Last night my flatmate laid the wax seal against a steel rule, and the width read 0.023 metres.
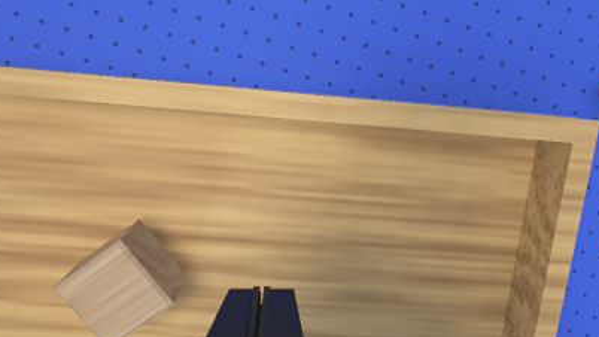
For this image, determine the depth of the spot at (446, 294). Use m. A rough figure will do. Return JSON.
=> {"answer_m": 0.2}
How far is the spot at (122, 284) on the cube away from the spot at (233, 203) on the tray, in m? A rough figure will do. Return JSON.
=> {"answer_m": 0.05}
